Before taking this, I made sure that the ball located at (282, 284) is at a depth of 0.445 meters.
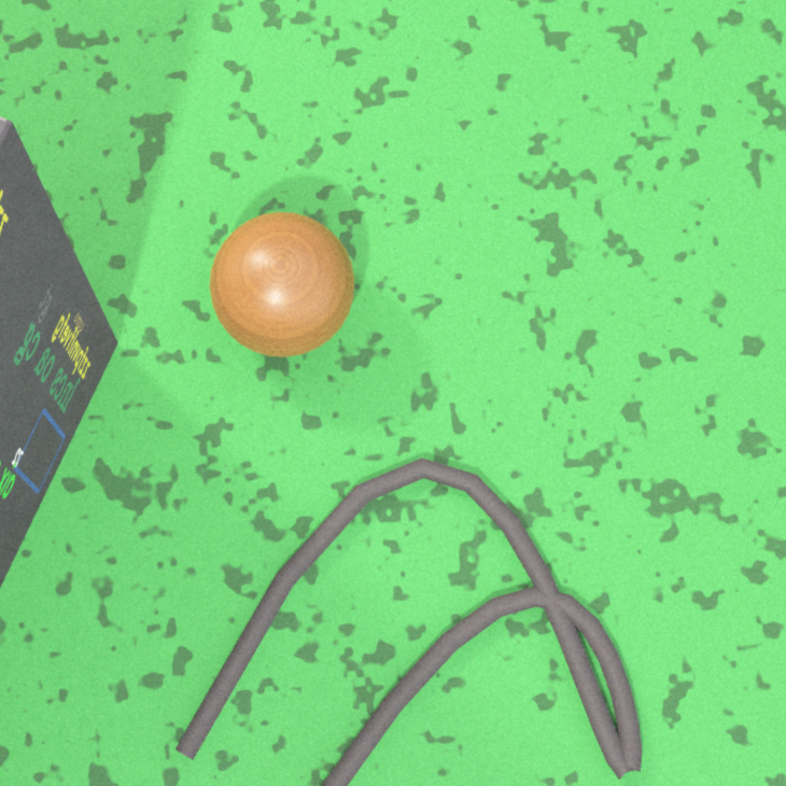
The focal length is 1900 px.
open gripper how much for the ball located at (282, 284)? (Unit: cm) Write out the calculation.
Distance from the camera = 44.5 cm (as stated)
Endpoints: (210, 284), (353, 284)
Size in the image = 353 - 210 = 143 px
Physical size = distance from the camera * size in the image / focal length = 44.5 * 143 / 1900 = 3.3 cm
